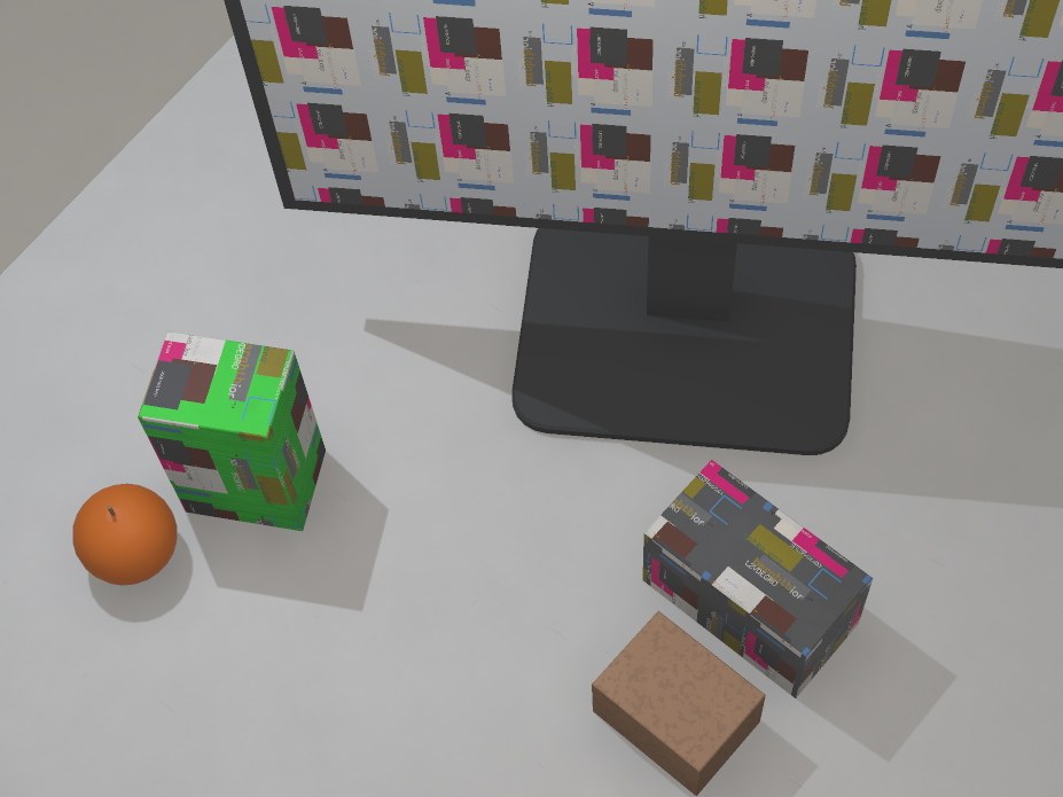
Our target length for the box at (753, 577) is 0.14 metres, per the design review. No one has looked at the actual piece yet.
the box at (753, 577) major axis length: 0.131 metres
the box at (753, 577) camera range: 1.031 metres
